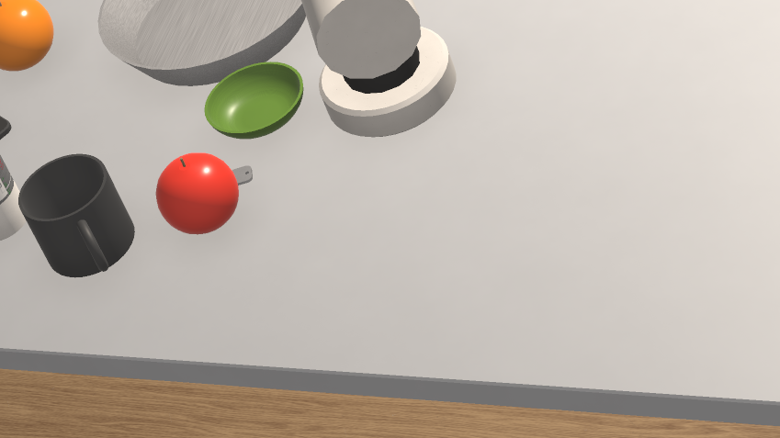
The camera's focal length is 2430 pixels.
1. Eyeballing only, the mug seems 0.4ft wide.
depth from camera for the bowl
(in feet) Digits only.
7.9
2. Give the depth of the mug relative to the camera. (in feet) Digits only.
7.4
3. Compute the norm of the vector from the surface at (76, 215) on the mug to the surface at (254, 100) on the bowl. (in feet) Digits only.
0.8
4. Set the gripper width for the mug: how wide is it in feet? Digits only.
0.3
